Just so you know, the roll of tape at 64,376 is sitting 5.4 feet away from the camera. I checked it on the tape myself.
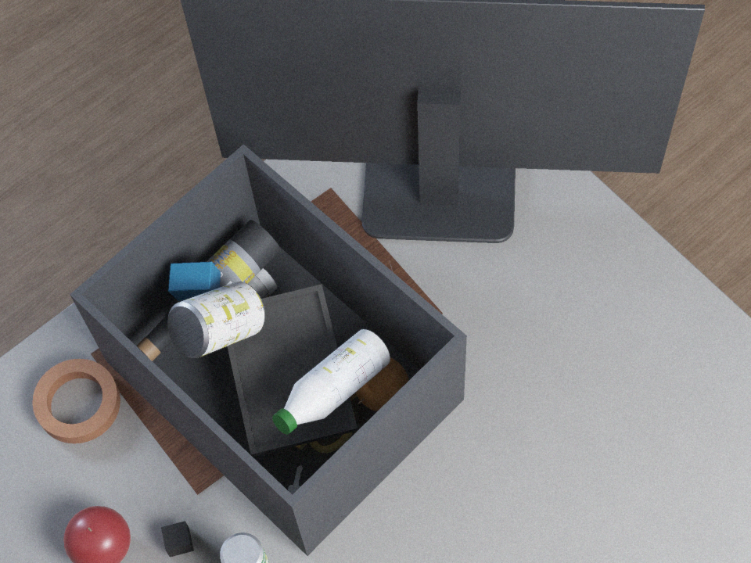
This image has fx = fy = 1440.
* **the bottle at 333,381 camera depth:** 4.9 feet.
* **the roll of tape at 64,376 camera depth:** 5.4 feet.
